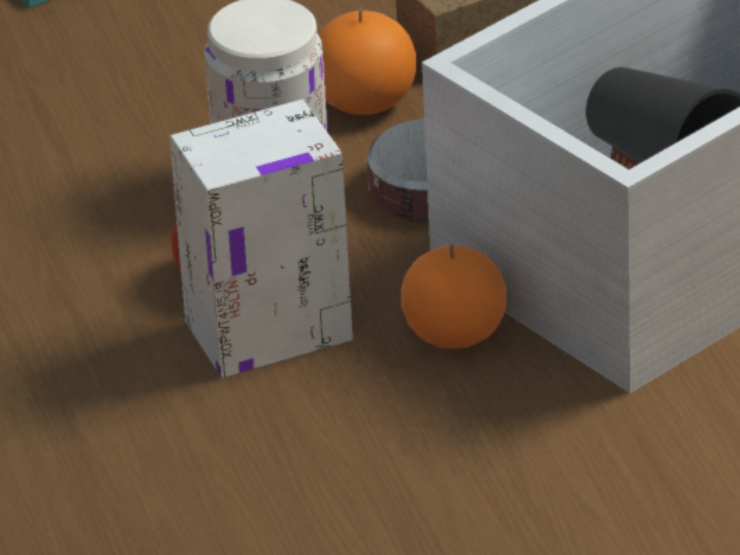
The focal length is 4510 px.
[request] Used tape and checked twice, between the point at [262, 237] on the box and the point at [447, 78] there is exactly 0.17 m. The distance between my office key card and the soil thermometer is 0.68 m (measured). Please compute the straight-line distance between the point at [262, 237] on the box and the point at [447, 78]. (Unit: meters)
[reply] 0.17 m
